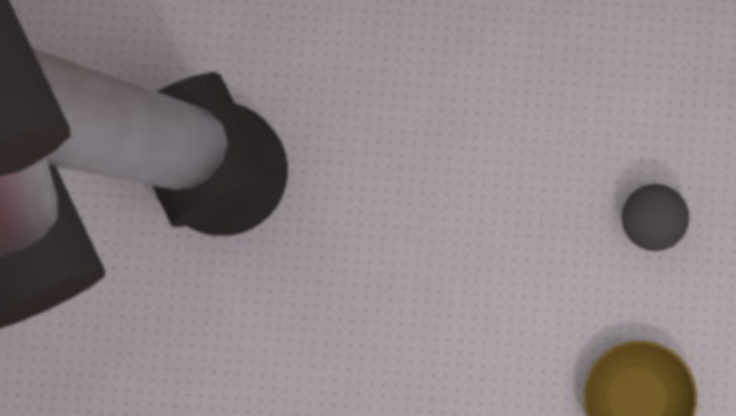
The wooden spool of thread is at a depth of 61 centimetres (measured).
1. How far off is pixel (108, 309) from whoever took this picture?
157 centimetres
